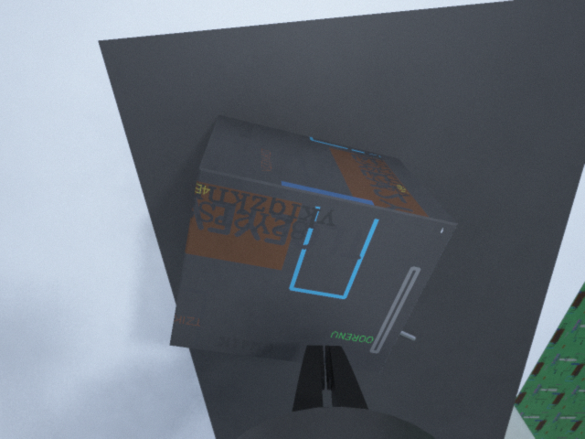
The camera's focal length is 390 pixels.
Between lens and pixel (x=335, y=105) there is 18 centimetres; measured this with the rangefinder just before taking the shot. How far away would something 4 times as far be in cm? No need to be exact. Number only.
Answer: 72
